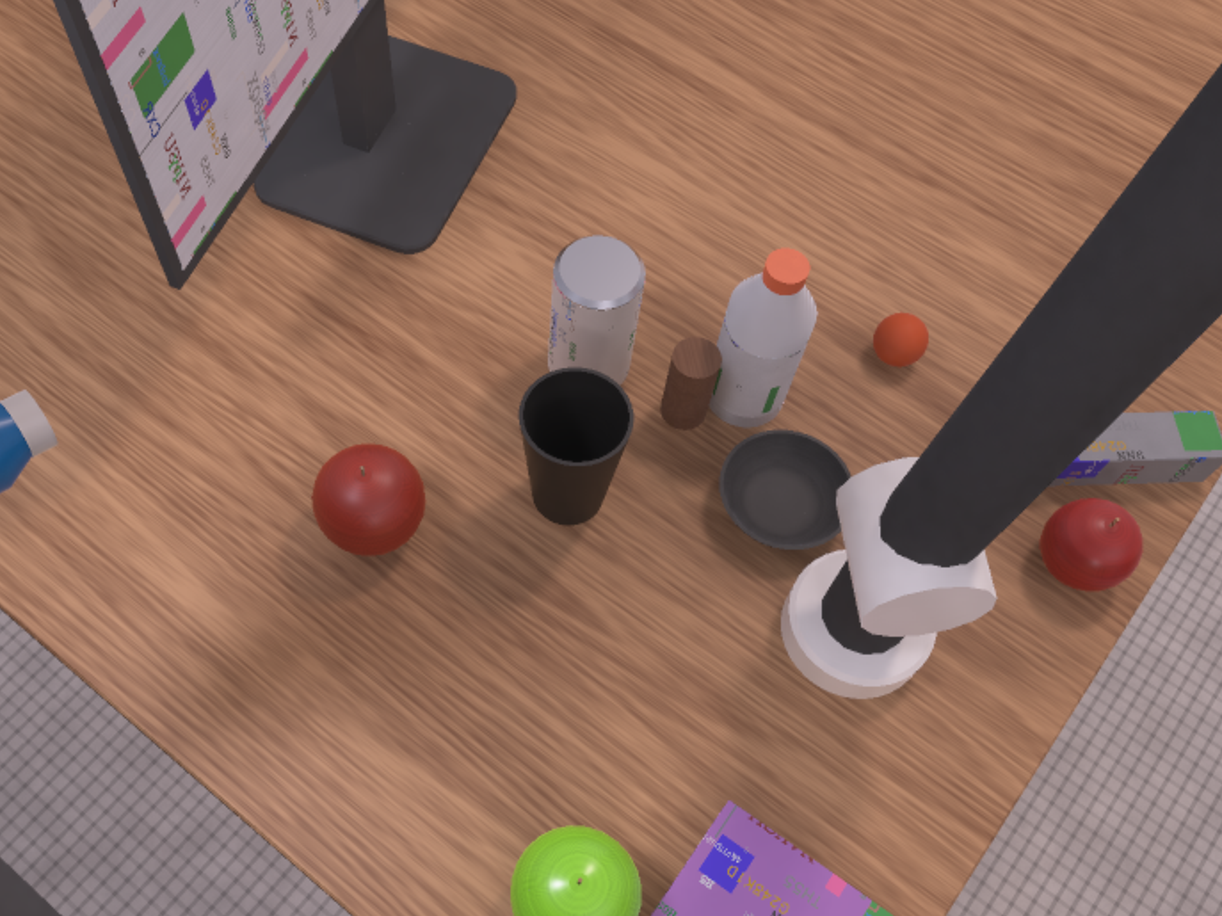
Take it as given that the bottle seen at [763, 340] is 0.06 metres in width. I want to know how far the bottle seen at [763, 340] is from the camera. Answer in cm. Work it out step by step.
Real span = 6.0 cm (given)
Edge pixels: (722, 323), (803, 350)
Span in the image = √((803 − 722)² + (350 − 323)²) = 85 px
Focal length ≈ 1170 px
Distance from the camera = focal length × real span / span in the image = 1170 × 6.0 / 85 = 82.6 cm
